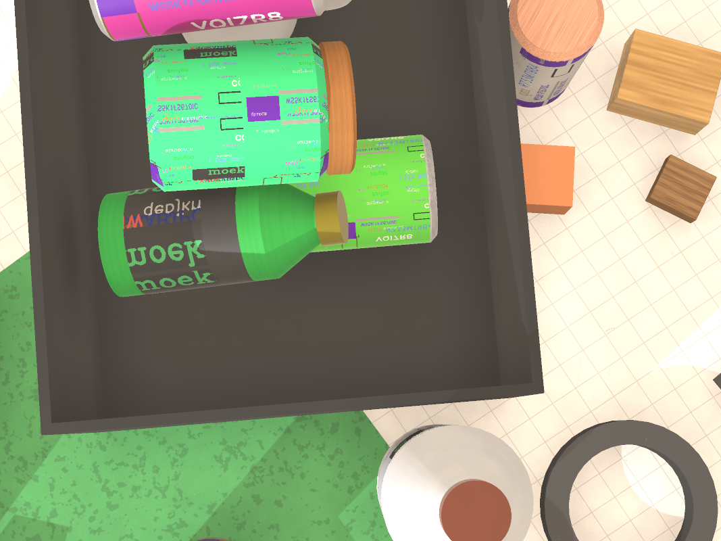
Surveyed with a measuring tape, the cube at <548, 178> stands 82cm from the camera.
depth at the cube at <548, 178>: 82cm
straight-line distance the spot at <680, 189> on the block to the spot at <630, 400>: 12cm
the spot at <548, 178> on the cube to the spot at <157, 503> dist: 27.8cm
